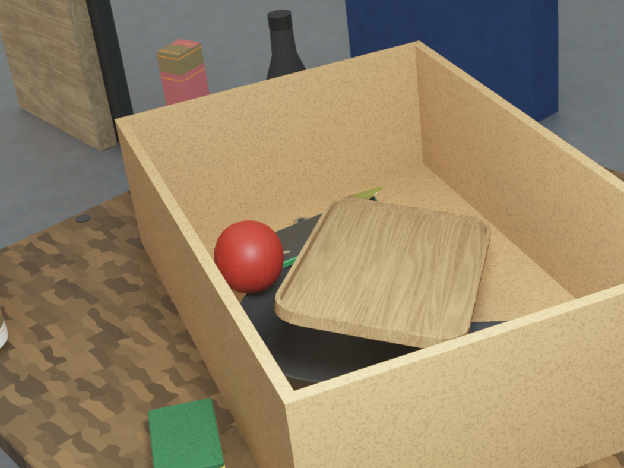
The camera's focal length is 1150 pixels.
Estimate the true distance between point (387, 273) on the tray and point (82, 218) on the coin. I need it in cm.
Approx. 53.8cm.

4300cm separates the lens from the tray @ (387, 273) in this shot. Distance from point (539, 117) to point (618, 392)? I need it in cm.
Approx. 244.5cm.

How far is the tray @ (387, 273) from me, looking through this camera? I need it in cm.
It looks closer to 113.1cm, so I'd double-check that 4300cm.

